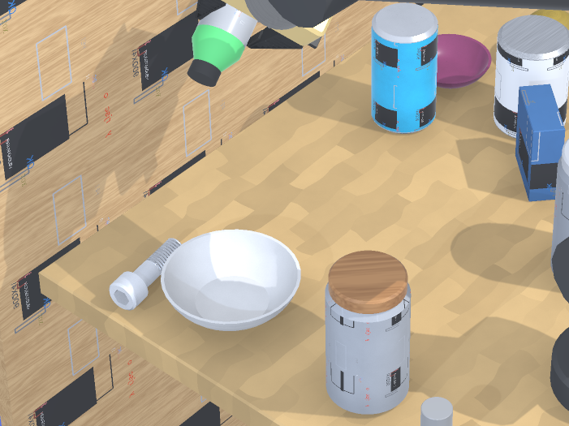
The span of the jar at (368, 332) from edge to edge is 7 cm.
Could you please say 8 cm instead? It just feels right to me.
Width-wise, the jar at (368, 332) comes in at 7 cm.
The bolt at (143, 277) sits 206 cm from the camera.
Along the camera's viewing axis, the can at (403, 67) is 221 cm out.
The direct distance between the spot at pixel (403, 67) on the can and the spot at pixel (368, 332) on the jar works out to 40 cm.
